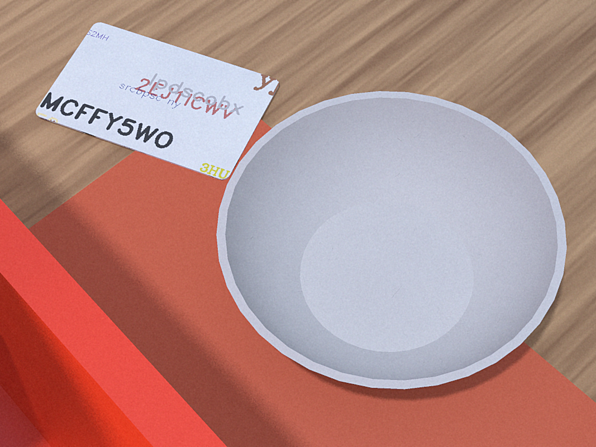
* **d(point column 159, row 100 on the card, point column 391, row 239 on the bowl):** 115 mm
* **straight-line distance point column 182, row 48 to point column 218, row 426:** 170 mm
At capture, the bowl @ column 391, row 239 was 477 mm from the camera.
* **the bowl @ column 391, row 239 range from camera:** 477 mm
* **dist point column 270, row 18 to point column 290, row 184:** 110 mm
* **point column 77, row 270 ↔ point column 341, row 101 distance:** 126 mm
